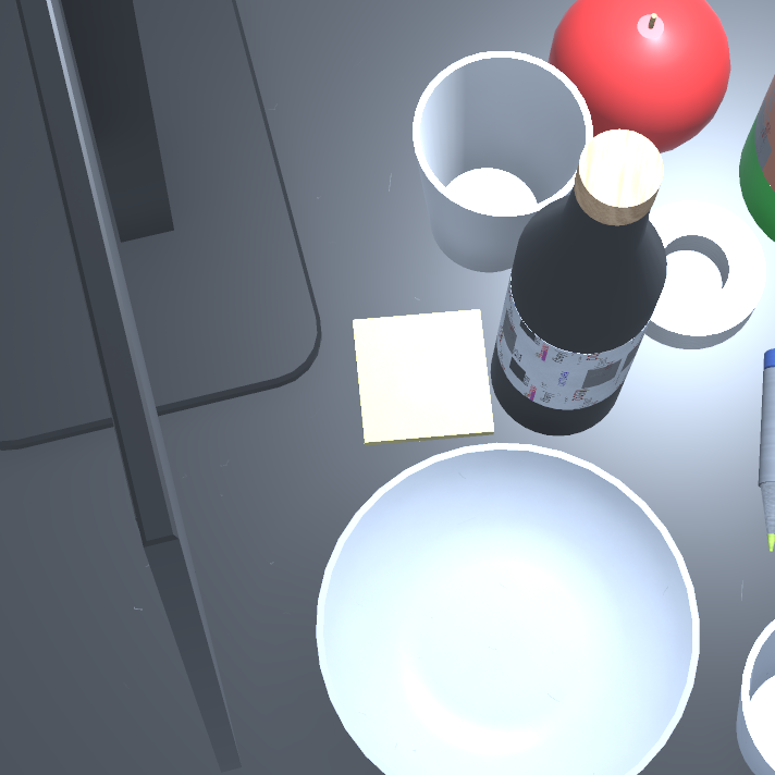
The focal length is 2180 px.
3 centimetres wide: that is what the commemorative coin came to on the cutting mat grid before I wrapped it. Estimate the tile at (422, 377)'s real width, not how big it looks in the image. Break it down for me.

Depth ≈ 98.3 cm
Endpoints: (358, 382), (486, 371)
Size in the image = √((486 - 358)² + (382 - 371)²) = 128 px
Physical size = depth · size in the image / focal length = 98.3 · 128 / 2180 = 5.8 cm
